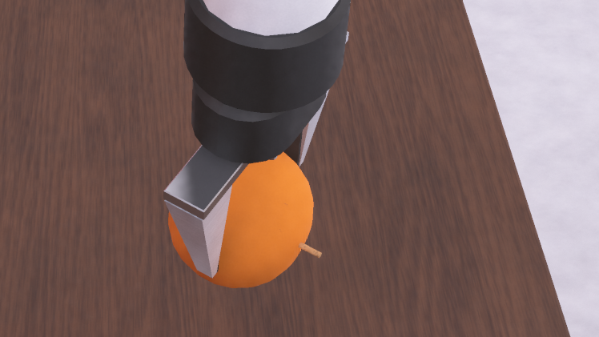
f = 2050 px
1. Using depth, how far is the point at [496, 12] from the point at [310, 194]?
Roughly 82 inches.
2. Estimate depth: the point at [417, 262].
Roughly 40 inches.
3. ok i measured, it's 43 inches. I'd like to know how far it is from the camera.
43 inches.
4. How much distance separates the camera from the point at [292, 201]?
Roughly 36 inches.
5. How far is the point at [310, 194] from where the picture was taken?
Roughly 37 inches.
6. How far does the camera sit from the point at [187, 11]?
Roughly 32 inches.
